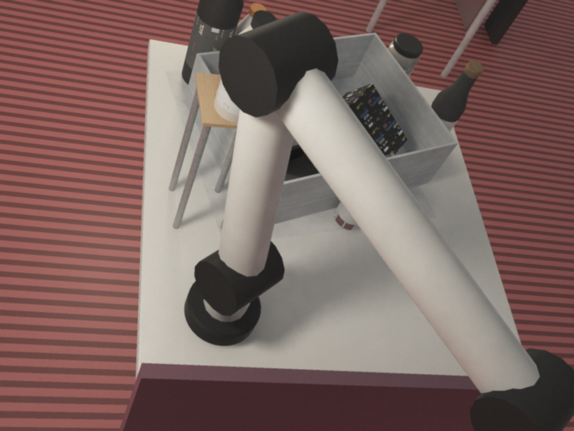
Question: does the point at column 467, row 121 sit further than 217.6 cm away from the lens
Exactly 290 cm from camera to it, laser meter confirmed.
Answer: Yes

